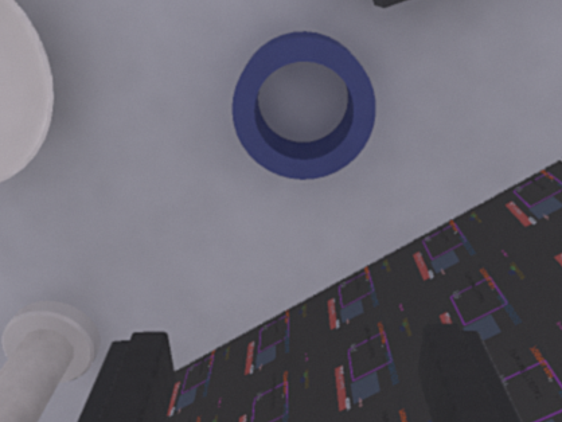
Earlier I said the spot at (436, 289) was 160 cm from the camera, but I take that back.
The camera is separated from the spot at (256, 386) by 104.2 cm.
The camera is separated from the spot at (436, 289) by 94.6 cm.
